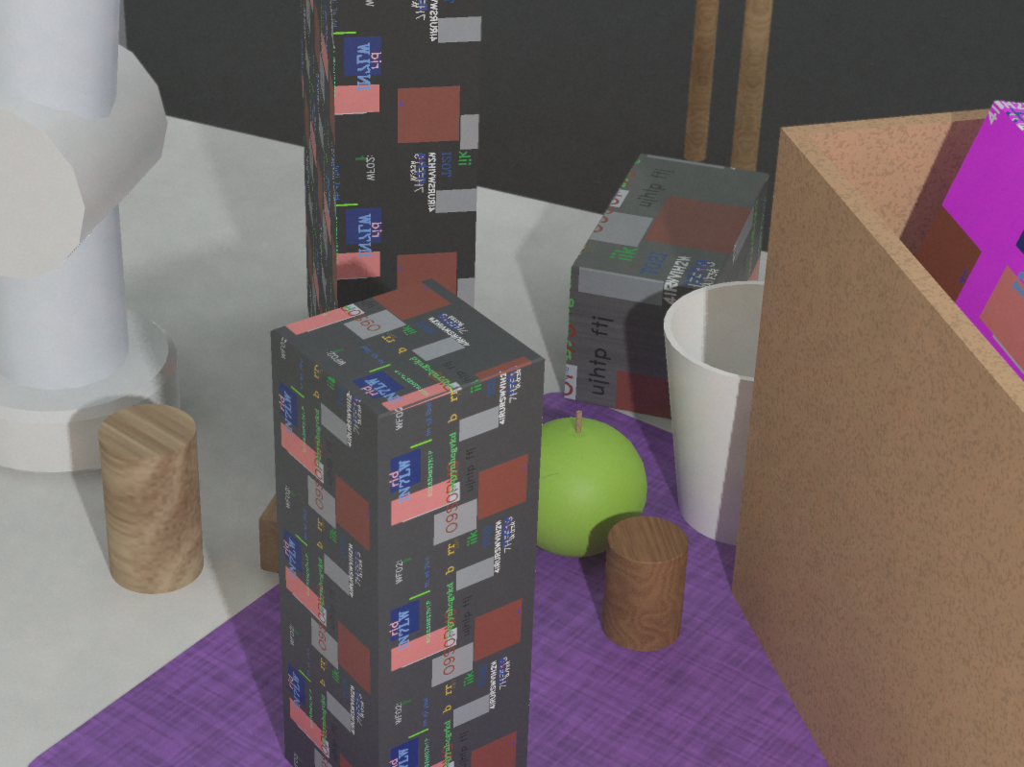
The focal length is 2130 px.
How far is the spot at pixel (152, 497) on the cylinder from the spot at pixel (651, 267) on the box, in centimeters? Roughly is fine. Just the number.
27
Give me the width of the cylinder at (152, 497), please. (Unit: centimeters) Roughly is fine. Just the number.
4
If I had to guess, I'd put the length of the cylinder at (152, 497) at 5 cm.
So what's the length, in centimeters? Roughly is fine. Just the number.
8
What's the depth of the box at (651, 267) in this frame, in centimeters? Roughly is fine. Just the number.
101
